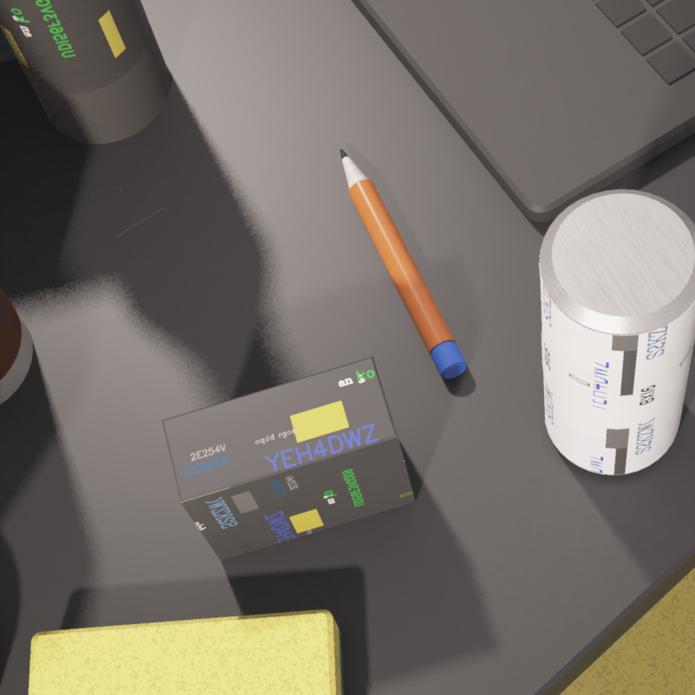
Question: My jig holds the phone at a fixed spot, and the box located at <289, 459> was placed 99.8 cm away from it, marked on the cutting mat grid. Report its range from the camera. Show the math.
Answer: Depth = 99.8 cm (given)
Answer: 99.8 cm
